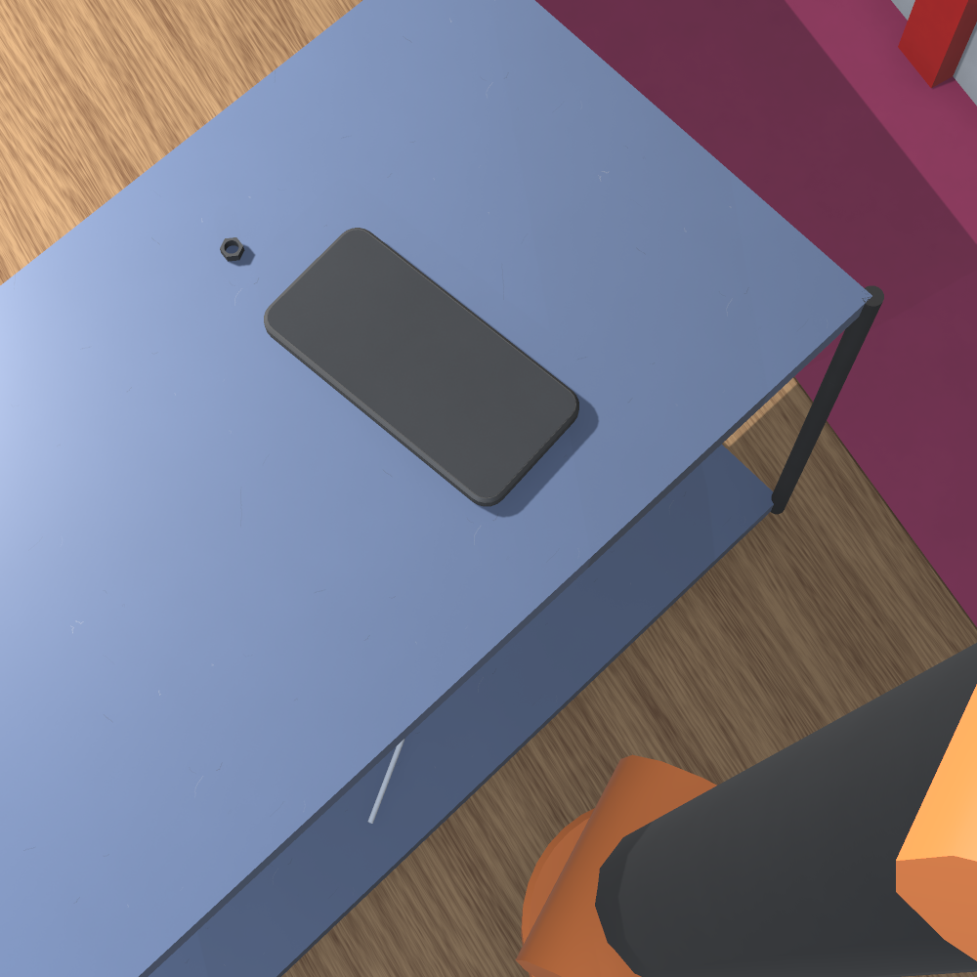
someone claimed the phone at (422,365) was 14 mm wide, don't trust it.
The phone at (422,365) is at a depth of 794 mm.
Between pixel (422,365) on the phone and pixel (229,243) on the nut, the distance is 113 mm.
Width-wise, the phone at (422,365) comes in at 69 mm.
